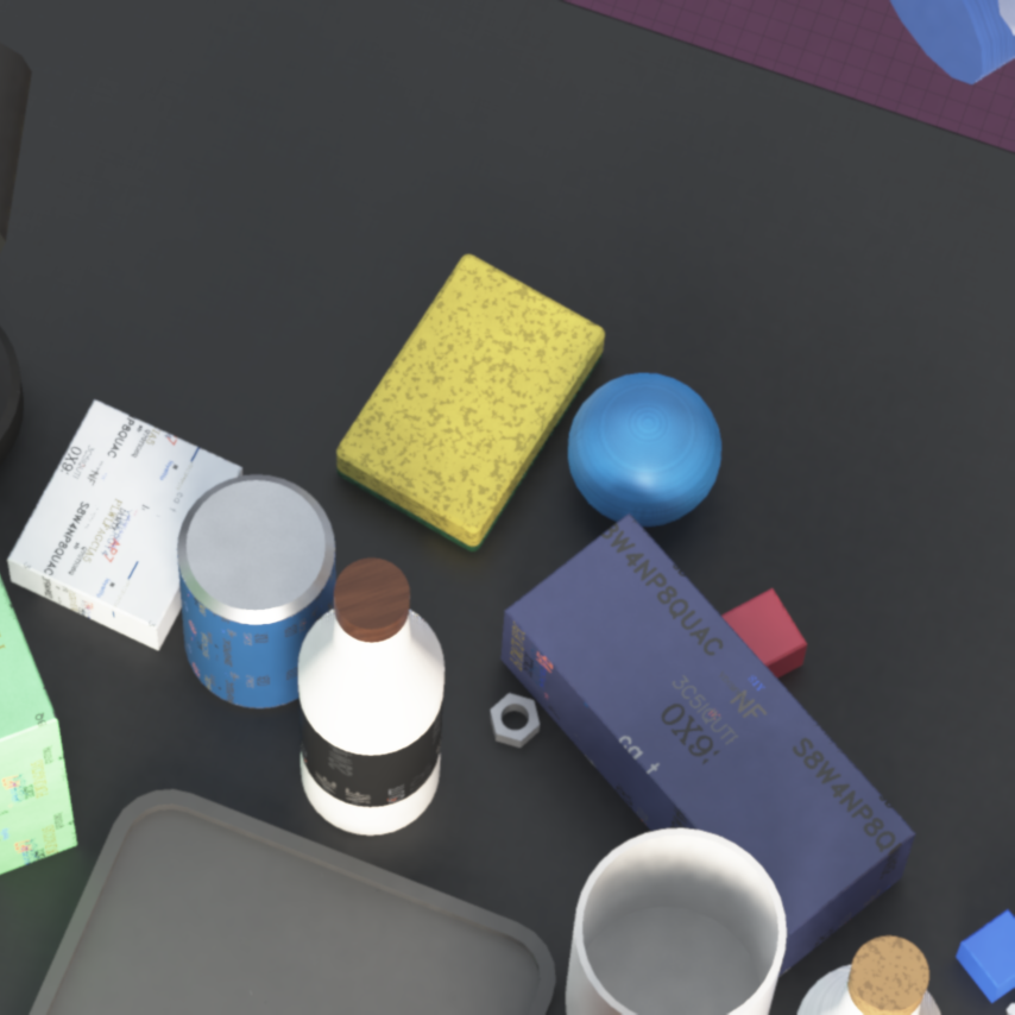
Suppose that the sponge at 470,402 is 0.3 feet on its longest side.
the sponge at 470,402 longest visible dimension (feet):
0.3
